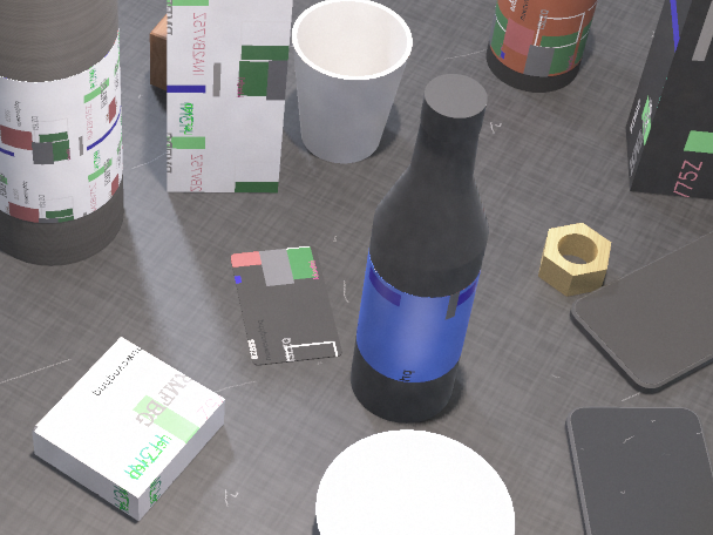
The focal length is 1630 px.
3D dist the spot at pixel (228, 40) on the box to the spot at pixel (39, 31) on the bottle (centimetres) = 13.3
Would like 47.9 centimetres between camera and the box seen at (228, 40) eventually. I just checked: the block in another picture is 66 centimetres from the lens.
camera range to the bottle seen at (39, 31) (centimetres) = 84.3
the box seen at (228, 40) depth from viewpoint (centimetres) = 94
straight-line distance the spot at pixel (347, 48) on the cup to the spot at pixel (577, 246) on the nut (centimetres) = 19.6
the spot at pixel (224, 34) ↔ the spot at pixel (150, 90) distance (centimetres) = 17
